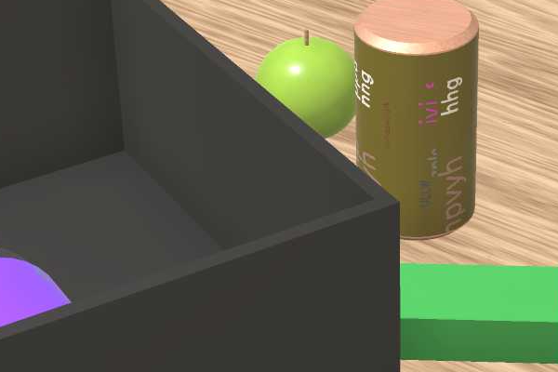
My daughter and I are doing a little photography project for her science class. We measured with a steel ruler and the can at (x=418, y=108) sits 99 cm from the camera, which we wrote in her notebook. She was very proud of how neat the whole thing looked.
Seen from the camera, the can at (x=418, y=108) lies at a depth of 99 cm.
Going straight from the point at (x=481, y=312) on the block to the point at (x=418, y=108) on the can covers 12 cm.
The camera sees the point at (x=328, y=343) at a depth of 86.8 cm.
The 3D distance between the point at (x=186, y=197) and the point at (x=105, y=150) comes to 8.3 cm.
